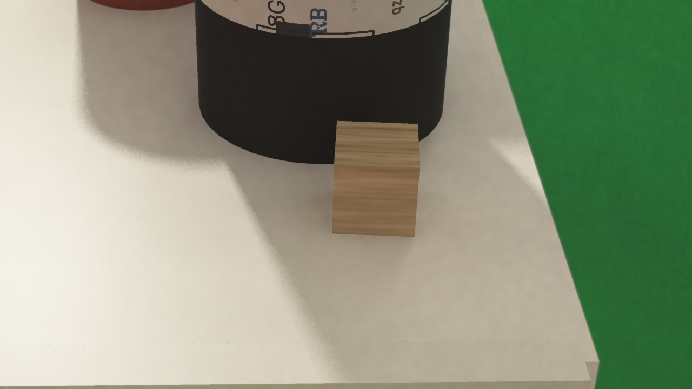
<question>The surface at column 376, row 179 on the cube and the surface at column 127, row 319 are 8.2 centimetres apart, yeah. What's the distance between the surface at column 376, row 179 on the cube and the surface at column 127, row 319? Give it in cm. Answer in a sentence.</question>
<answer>The segment joining the surface at column 376, row 179 on the cube and the surface at column 127, row 319 has a length of 8.2 centimetres.</answer>
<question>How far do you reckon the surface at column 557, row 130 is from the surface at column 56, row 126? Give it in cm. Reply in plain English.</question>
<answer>Straight-line distance, the surface at column 557, row 130 to the surface at column 56, row 126: 70.9 centimetres.</answer>
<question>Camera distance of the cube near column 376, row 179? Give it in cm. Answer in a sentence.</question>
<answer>The camera sees the cube near column 376, row 179 at a depth of 36.3 centimetres.</answer>
